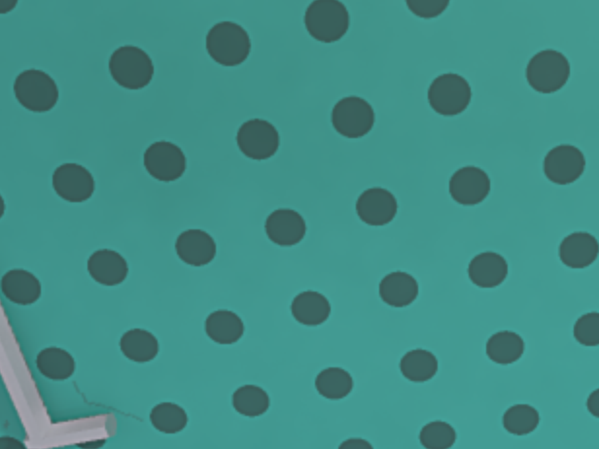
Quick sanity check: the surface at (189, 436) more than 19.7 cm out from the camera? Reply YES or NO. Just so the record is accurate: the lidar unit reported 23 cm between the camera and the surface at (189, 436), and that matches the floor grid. YES
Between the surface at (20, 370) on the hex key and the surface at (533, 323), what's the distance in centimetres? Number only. 14.8
